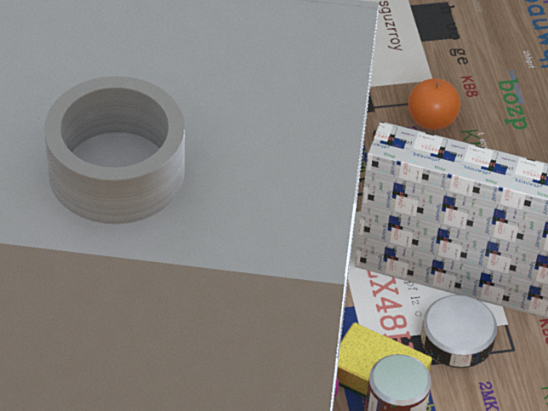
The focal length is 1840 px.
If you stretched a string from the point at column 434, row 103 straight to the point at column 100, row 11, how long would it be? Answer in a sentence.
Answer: The straight-line distance between the point at column 434, row 103 and the point at column 100, row 11 is 0.93 metres.
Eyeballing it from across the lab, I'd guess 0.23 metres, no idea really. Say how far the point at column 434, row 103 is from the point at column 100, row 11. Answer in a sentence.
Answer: A string stretched from the point at column 434, row 103 to the point at column 100, row 11 would measure 0.93 metres.
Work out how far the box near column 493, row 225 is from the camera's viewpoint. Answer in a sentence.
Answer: The box near column 493, row 225 sits 2.06 metres from the camera.
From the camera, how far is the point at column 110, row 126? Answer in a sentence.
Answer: The point at column 110, row 126 sits 1.34 metres from the camera.
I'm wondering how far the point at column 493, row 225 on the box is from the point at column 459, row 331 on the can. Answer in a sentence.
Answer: The segment joining the point at column 459, row 331 on the can and the point at column 493, row 225 on the box has a length of 0.13 metres.
